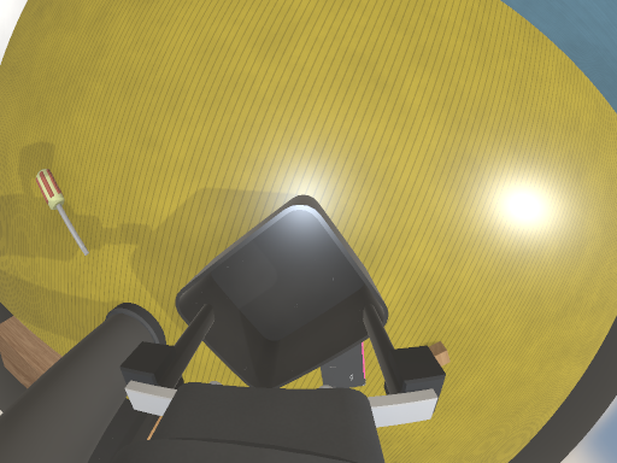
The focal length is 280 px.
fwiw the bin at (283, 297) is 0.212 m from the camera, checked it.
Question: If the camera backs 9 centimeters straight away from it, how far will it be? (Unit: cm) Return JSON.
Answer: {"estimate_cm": 30.2}

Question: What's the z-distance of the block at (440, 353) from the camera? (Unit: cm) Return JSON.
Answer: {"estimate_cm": 20.9}

